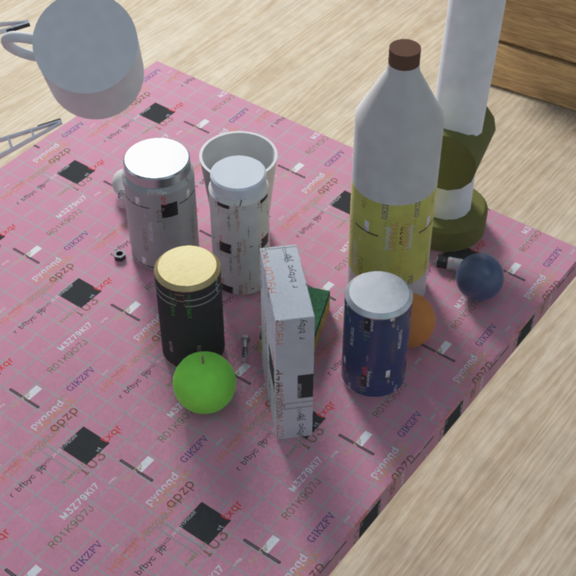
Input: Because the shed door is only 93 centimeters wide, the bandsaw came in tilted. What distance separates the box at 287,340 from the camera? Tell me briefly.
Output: 108.2 centimeters from the camera.
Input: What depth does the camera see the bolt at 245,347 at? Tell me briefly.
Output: 125.8 centimeters, roughly.
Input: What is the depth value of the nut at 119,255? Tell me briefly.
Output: Around 137.1 centimeters.
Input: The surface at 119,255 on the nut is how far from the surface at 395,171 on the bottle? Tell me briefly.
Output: Looks like 36.9 centimeters.
